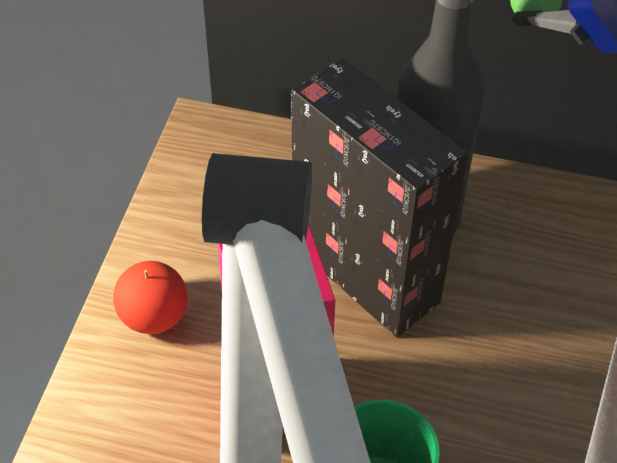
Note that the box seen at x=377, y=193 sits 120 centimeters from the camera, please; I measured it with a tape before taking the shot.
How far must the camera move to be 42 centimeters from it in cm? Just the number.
78
